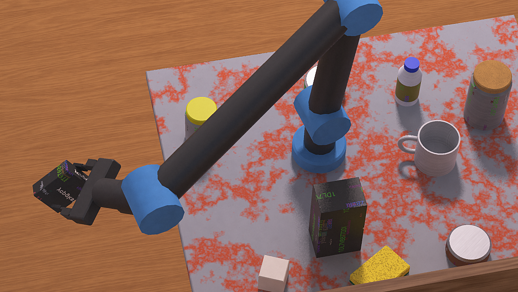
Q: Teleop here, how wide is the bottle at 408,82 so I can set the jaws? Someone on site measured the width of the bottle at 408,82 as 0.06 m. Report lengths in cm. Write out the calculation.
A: True span ≈ 6.0 cm (your figure)
Answer: 6.0 cm
